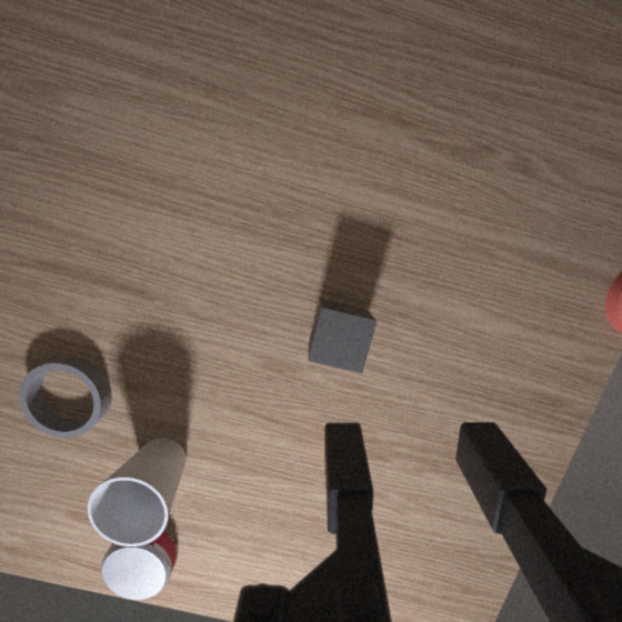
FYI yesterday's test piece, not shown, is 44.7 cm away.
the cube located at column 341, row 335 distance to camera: 35.8 cm.
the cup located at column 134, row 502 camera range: 40.5 cm.
